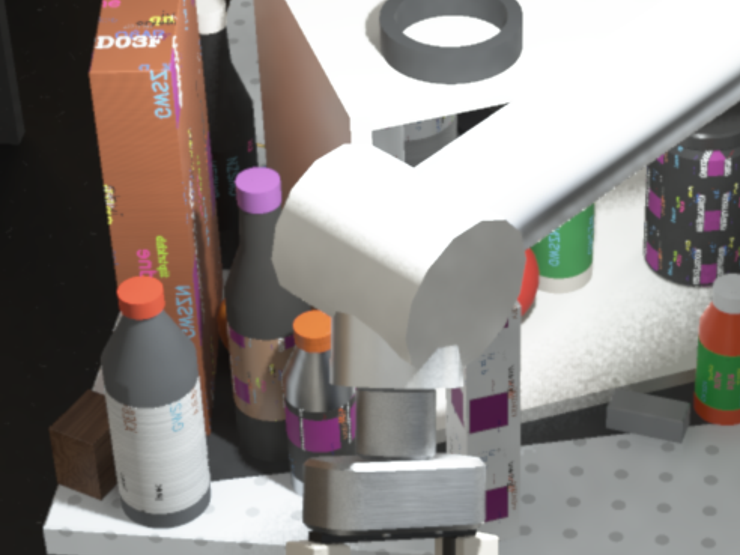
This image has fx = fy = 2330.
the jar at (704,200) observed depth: 1.77 meters
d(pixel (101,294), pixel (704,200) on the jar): 1.53 meters
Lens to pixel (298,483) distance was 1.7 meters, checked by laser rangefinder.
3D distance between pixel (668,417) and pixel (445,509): 0.46 meters
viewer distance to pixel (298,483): 1.7 meters
